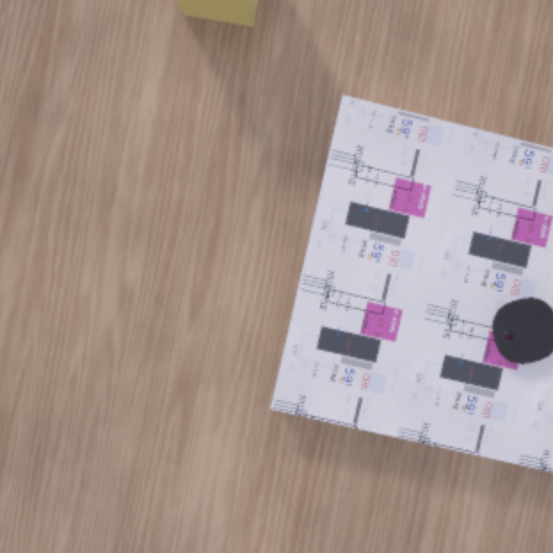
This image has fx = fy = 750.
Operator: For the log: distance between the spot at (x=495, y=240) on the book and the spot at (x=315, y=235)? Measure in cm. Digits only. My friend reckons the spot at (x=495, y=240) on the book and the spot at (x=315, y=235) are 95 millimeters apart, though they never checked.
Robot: 7.4
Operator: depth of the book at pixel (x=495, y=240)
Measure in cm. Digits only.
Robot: 30.5
